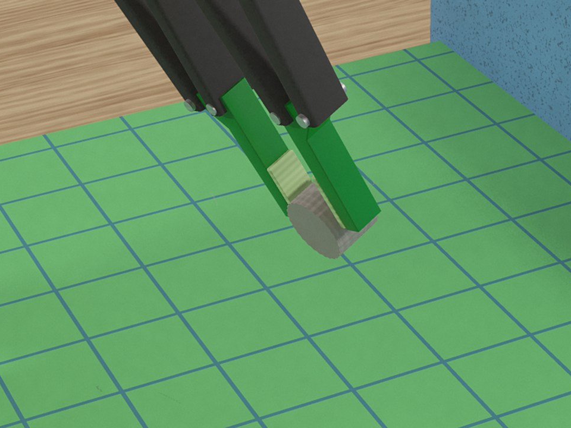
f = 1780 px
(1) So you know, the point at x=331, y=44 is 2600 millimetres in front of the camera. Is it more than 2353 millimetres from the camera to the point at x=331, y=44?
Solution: yes
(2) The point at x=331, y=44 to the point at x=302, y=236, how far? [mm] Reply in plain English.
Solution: Measured in 3D, the distance from the point at x=331, y=44 to the point at x=302, y=236 is 2083 millimetres.
